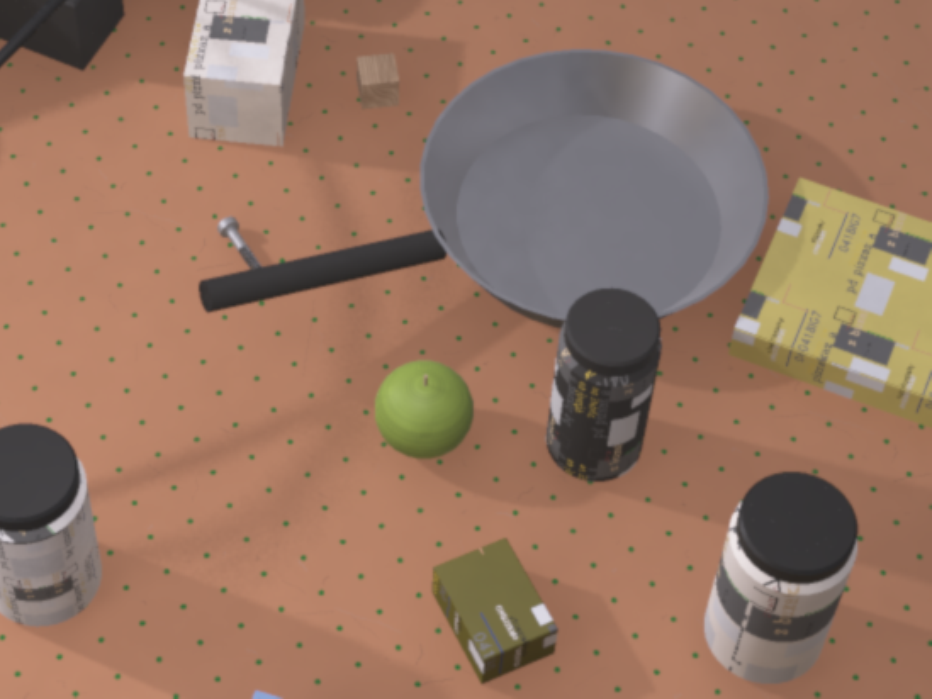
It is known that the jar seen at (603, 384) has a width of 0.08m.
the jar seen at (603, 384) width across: 0.08m
